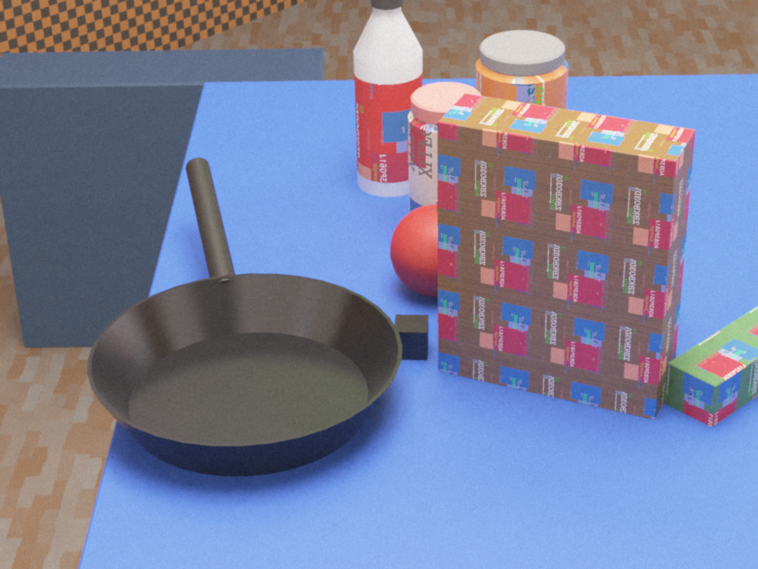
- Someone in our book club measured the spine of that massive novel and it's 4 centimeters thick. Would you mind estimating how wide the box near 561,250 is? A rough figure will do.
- 18 centimeters
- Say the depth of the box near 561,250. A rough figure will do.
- 118 centimeters
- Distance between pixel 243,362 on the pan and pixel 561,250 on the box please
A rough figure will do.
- 28 centimeters
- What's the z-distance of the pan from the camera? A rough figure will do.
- 129 centimeters
